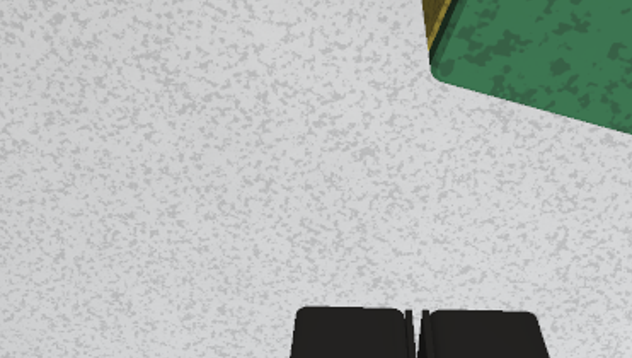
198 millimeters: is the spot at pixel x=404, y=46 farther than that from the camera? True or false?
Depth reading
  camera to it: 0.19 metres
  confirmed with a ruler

false

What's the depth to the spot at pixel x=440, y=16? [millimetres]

155

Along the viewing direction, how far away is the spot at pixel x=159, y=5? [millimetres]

186

